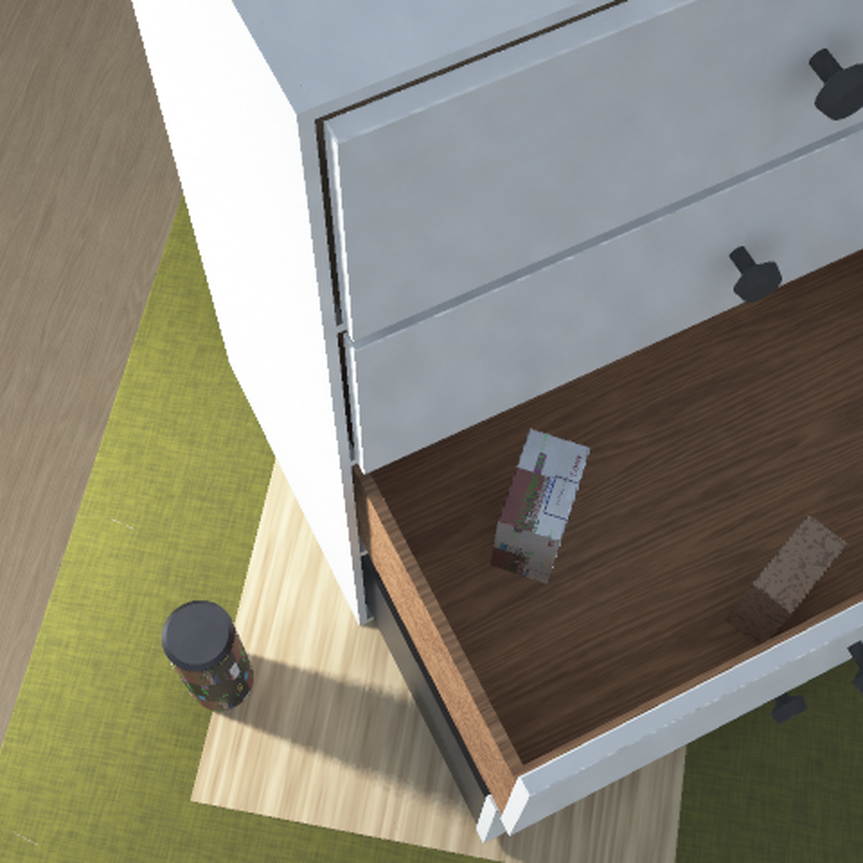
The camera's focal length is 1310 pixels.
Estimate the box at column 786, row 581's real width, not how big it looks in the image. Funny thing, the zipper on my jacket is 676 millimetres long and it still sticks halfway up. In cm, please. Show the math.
Distance ≈ 82.6 cm
Edges: (768, 566), (804, 596)
Apparent span = √((804 - 768)² + (596 - 566)²) = 47 px
Actual span = distance · apparent span / focal length = 82.6 · 47 / 1310 = 3.0 cm
